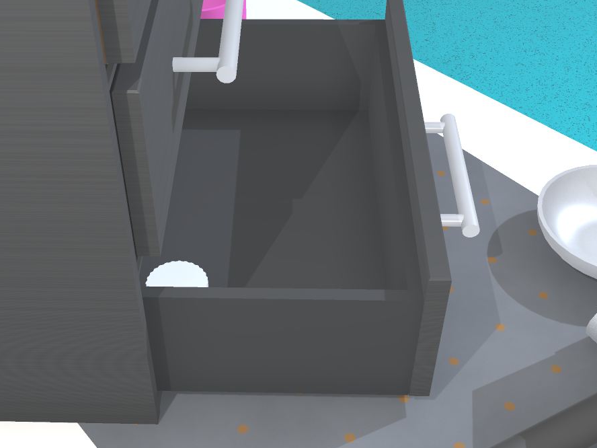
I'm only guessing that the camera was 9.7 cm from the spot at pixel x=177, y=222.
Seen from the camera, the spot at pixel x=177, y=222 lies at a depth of 62.8 cm.
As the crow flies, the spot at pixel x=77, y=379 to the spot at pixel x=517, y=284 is 30.4 cm.
